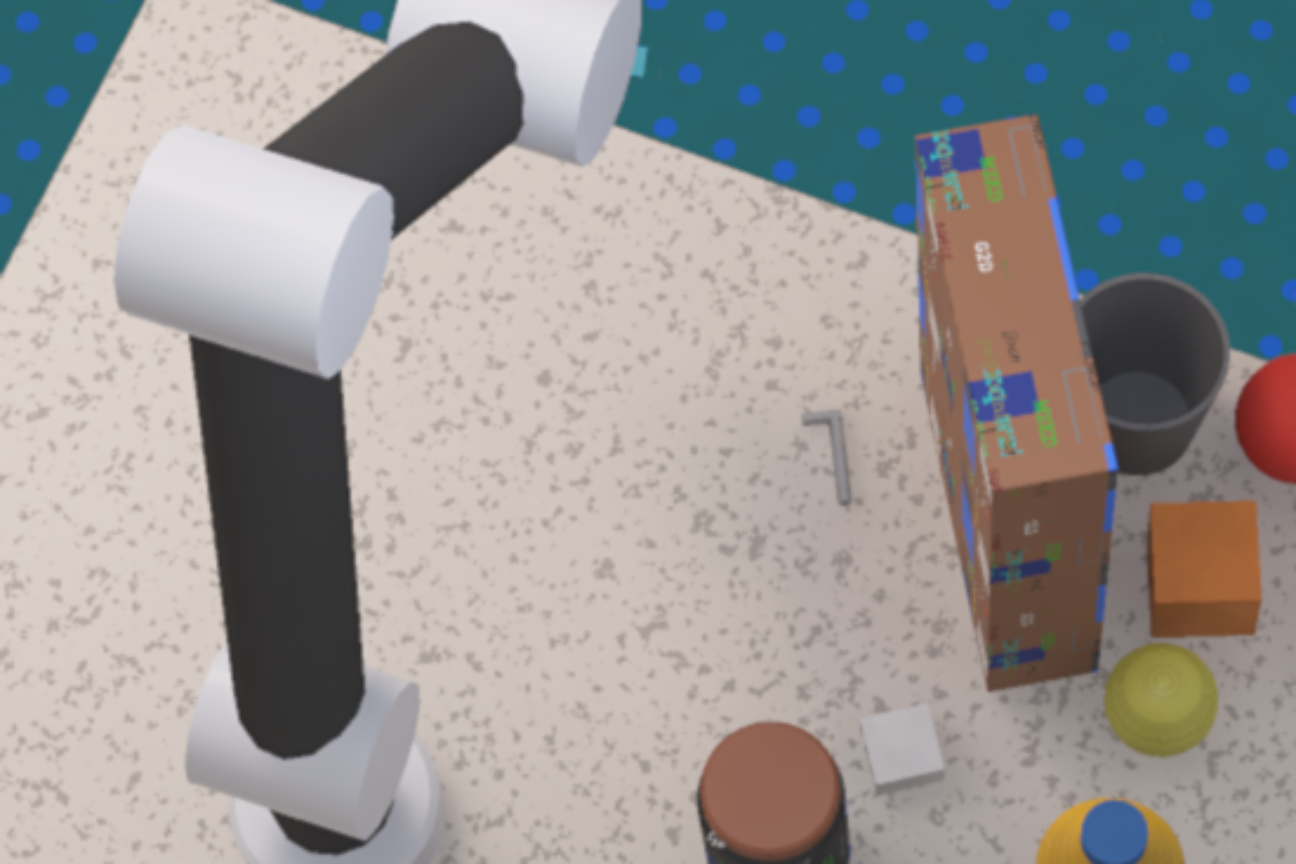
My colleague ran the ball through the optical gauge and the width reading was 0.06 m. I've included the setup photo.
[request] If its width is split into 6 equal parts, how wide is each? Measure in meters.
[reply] It works out to 0.01 m.
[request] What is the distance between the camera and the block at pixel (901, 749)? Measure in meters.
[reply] The depth is 2.28 m.
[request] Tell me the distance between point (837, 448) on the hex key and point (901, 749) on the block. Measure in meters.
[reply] 0.18 m
